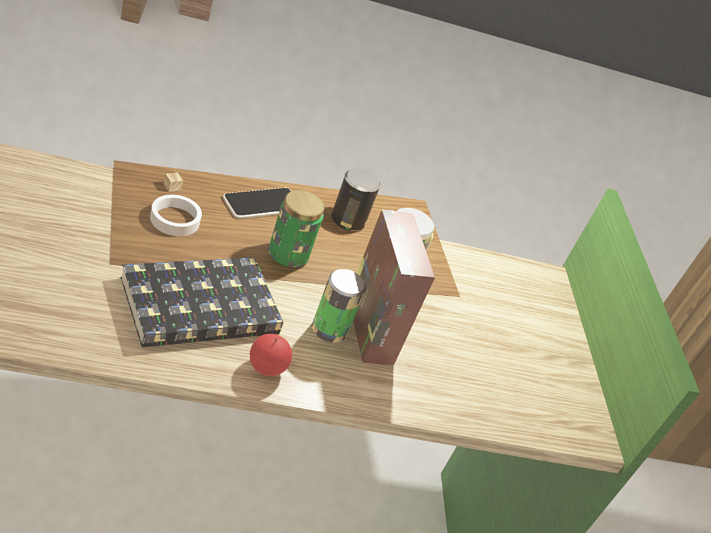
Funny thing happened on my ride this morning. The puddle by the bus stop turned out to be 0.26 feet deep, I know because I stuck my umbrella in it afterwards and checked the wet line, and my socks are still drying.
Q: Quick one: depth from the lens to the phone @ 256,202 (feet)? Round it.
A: 6
